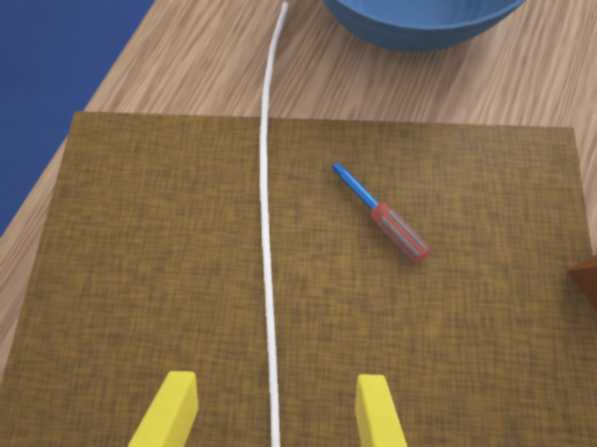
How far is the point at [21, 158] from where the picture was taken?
1081 millimetres.
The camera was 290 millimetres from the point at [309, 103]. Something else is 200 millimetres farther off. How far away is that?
490 millimetres.
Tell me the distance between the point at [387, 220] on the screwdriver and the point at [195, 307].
159 millimetres.
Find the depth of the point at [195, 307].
251 millimetres.
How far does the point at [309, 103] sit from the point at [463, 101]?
131 millimetres.
